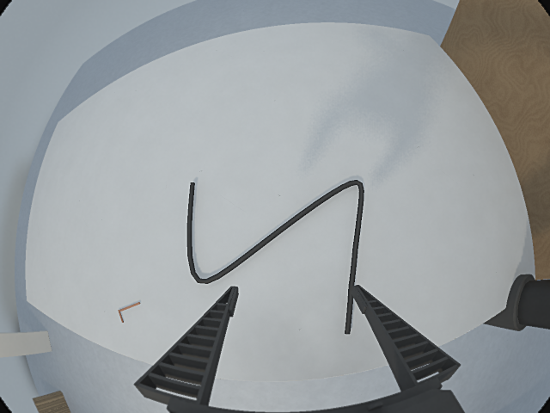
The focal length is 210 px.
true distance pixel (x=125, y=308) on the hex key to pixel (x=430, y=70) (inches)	25
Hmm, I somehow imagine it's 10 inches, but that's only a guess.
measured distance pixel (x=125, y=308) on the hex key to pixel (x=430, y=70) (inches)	25
